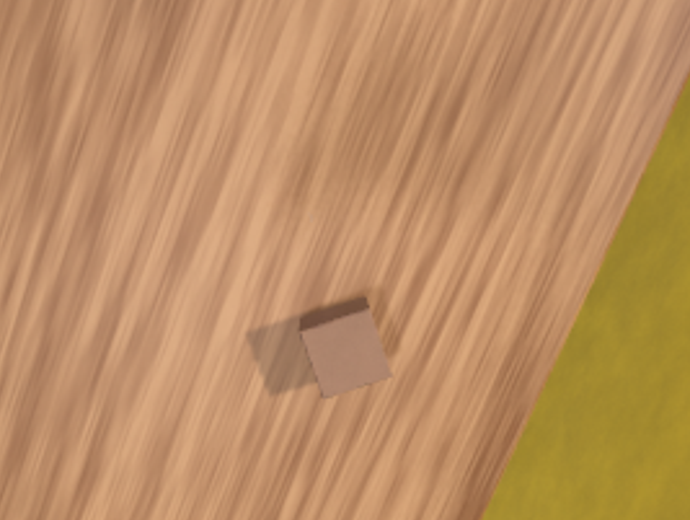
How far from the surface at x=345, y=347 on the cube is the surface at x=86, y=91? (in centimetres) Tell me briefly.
My estimate is 15.3 cm.

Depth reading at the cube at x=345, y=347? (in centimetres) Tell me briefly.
The cube at x=345, y=347 sits about 37.8 cm away.

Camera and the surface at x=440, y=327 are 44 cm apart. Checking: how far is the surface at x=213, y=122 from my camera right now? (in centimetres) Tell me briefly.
That's 42.4 cm.

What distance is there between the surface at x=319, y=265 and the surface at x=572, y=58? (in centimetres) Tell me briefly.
14.6 cm

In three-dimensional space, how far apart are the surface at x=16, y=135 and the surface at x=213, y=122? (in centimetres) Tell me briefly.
Straight line: 9 cm.

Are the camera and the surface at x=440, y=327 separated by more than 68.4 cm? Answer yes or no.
No

